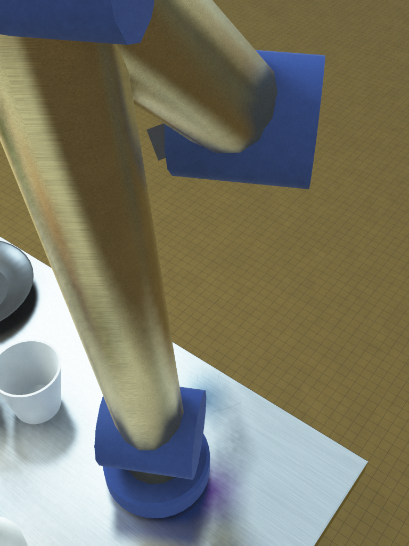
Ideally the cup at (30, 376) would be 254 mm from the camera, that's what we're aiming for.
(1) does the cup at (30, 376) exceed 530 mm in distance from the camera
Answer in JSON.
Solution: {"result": true}
